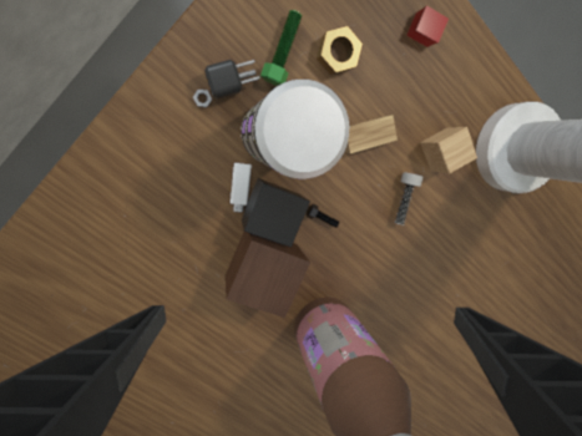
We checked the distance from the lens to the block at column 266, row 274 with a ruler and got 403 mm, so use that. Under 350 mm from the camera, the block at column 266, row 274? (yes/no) No
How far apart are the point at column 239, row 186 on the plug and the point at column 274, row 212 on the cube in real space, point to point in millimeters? 67
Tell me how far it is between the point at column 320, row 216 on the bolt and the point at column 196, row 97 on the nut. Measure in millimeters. 206
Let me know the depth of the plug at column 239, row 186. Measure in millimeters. 442
